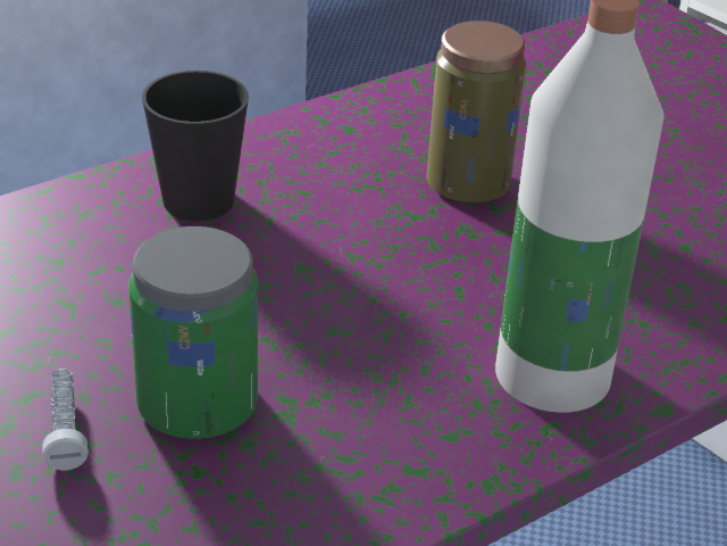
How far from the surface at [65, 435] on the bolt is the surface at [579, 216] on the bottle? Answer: 38 cm.
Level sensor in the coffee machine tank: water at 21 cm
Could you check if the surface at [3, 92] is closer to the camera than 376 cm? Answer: Yes.
